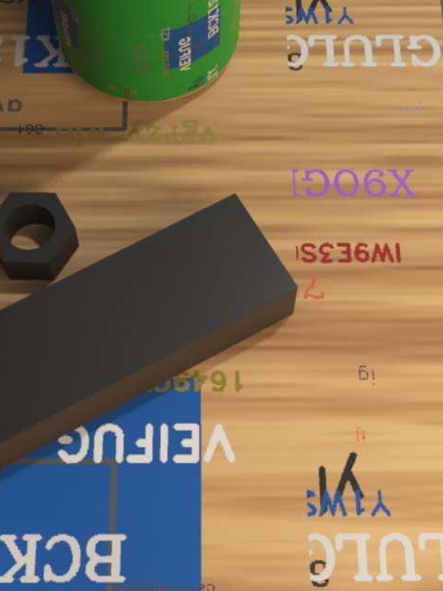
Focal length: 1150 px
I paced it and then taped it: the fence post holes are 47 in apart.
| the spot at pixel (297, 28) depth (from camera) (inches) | 16.6 |
